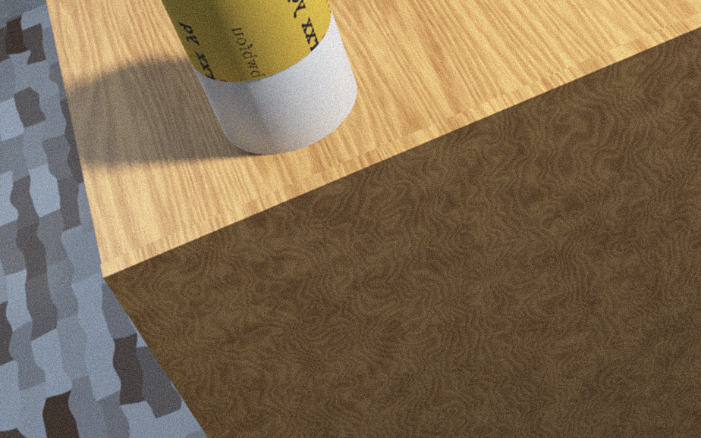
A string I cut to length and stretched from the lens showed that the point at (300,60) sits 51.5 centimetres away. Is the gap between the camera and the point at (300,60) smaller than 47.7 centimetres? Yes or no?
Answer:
no
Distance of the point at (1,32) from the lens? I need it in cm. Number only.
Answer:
412.5
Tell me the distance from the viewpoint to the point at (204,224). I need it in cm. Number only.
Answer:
52.8
